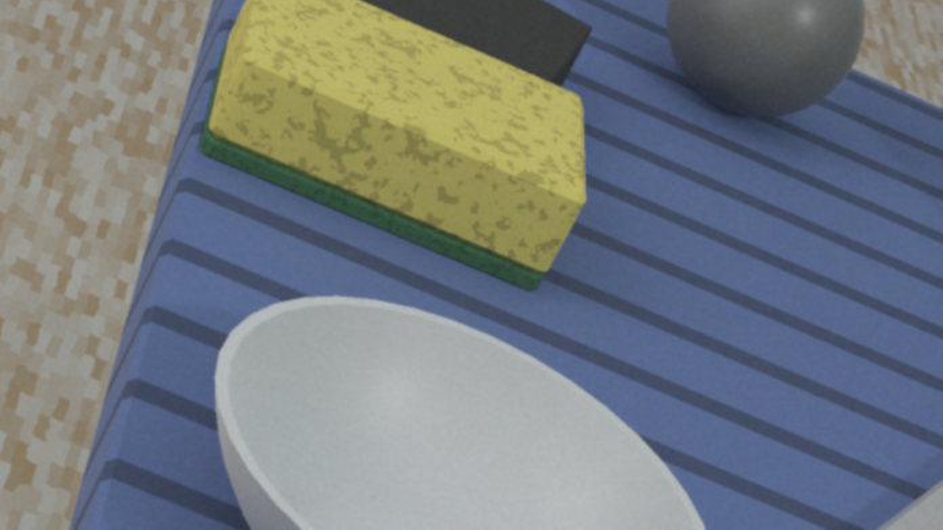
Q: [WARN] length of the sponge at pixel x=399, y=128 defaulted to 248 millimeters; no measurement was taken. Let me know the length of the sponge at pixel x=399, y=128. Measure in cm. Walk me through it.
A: Depth ≈ 82.4 cm
Endpoints: (223, 52), (581, 206)
Apparent size = √((581 - 223)² + (206 - 52)²) = 390 px
Focal length ≈ 2940 px
True size = depth × apparent size / focal length = 82.4 × 390 / 2940 = 10.9 cm
